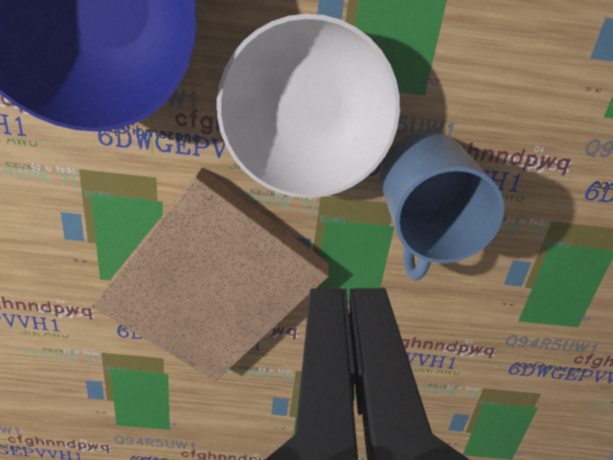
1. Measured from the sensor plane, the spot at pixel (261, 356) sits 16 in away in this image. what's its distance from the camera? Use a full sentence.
Relative to the camera, the spot at pixel (261, 356) sits at a depth of 16 in.
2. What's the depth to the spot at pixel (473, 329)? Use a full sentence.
The z-distance from the camera to the spot at pixel (473, 329) is 15 in.
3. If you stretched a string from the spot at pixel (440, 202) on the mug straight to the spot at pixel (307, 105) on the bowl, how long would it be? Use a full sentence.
The Euclidean distance from the spot at pixel (440, 202) on the mug to the spot at pixel (307, 105) on the bowl measures 5 in.
